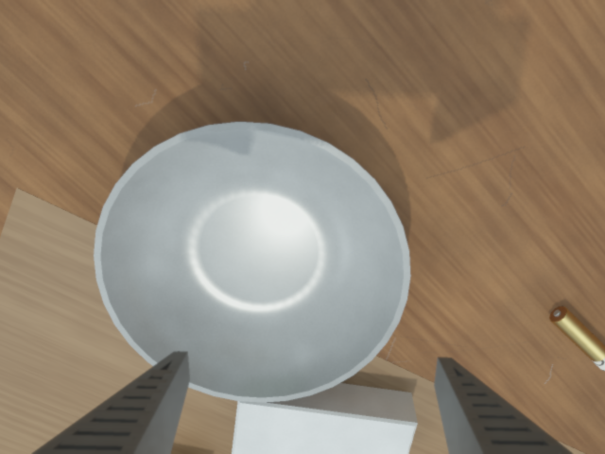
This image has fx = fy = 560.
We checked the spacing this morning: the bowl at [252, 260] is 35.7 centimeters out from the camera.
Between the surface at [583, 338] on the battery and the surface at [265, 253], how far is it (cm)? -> 21.4 cm
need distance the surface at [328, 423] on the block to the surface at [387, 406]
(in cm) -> 4.2 cm
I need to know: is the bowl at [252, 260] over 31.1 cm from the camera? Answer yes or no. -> yes
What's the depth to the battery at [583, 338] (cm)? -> 36.1 cm
